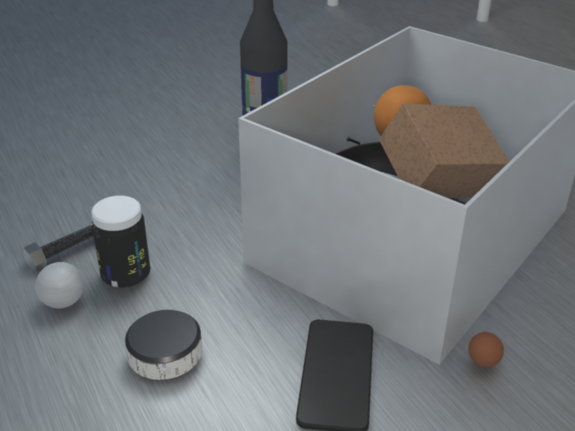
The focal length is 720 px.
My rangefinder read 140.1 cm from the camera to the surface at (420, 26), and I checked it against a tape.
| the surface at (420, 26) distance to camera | 140.1 cm |
